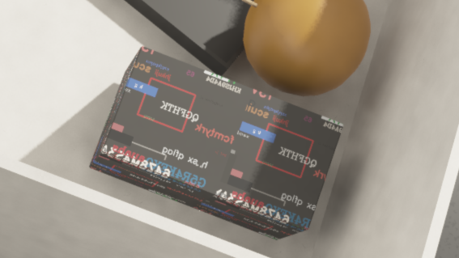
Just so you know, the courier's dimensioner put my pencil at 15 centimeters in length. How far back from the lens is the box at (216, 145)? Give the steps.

Real span ≈ 13.1 cm
Edge pixels: (111, 105), (322, 186)
Apparent span = √((322 − 111)² + (186 − 105)²) = 226 px
Focal length ≈ 1390 px
Depth = focal length × real span ÷ apparent span = 1390 × 13.1 ÷ 226 = 80.6 cm
